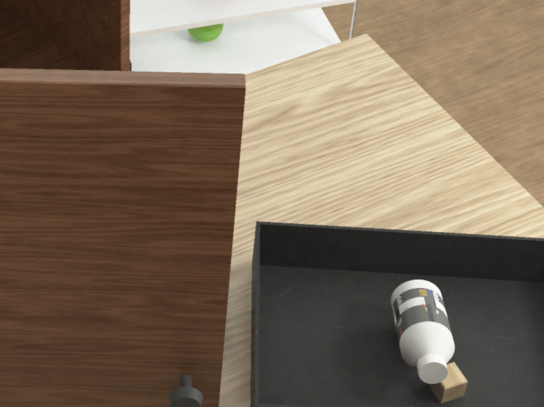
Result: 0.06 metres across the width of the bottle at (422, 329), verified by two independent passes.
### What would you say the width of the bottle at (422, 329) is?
0.06 metres.

